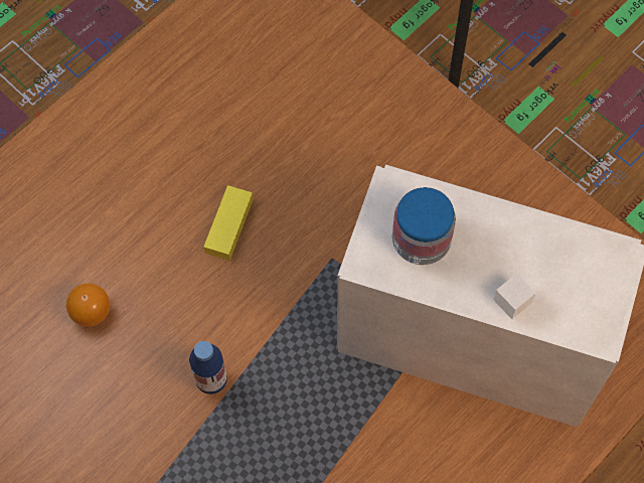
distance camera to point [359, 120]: 2.5 m
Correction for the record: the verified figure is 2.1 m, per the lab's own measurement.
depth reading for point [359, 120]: 2.1 m
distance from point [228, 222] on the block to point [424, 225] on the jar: 0.5 m
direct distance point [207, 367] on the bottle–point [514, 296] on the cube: 0.4 m
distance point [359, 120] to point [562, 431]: 0.6 m
